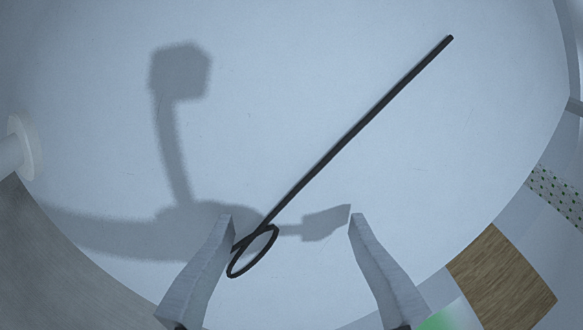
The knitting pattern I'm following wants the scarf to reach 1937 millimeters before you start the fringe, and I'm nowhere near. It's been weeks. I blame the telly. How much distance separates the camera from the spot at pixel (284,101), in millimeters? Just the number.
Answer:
126
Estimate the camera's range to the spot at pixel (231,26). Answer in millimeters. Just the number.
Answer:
104
